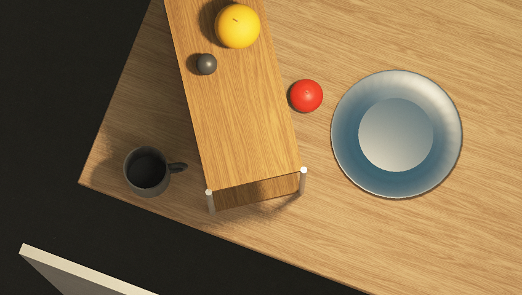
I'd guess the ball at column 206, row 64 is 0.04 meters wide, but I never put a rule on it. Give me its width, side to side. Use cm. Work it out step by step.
Depth ≈ 345.9 cm
Opposite edges: (195, 64), (216, 64)
Size in pixels = 216 - 195 = 21 px
Focal length ≈ 1950 px
True size = depth × size in pixels / focal length = 345.9 × 21 / 1950 = 3.7 cm
